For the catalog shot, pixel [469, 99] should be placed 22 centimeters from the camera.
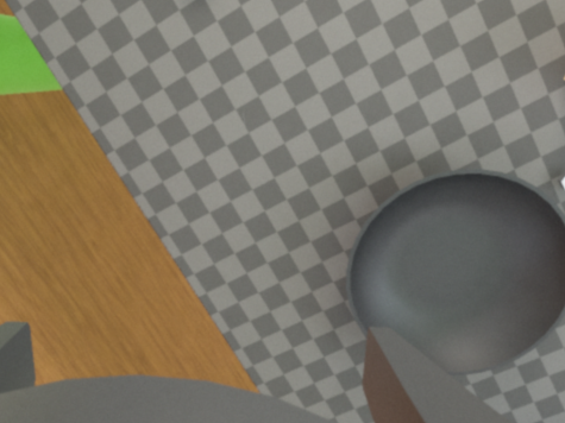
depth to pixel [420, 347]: 37 centimeters.
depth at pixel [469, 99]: 33 centimeters.
